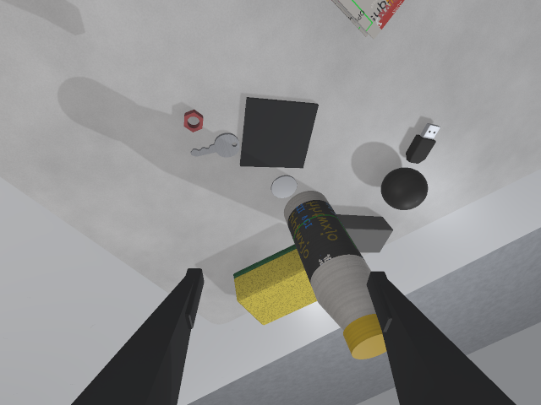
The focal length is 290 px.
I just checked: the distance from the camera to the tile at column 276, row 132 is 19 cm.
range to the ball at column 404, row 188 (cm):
21.1
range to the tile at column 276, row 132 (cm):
19
